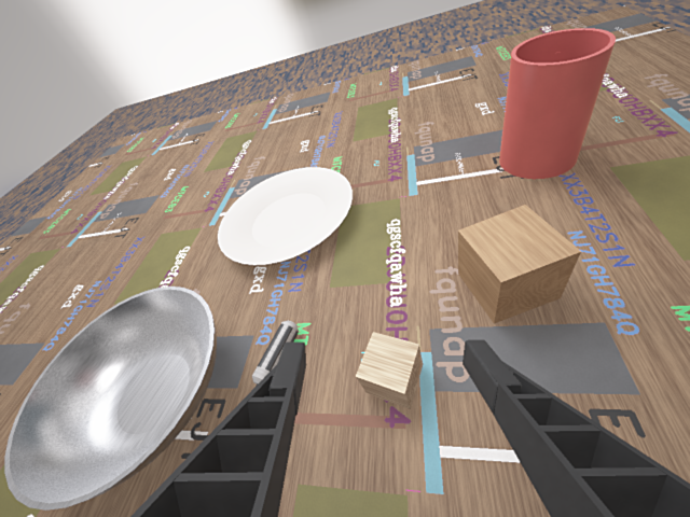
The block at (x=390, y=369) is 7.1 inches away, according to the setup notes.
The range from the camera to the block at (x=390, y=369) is 7.1 inches.
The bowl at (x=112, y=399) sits 9.9 inches from the camera.
